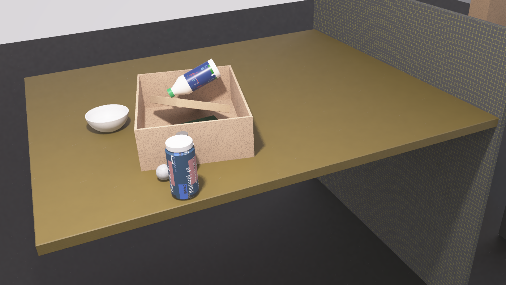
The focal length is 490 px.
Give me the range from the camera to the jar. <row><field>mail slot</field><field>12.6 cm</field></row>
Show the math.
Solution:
Physical size ~ 6.5 cm
Edge pixels: (167, 168), (196, 165)
Size in pixels = sqrt((196 - 167)**2 + (168 - 165)**2) = 29 px
Distance = focal length * physical size / size in pixels = 490 * 6.5 / 29 = 109.8 cm
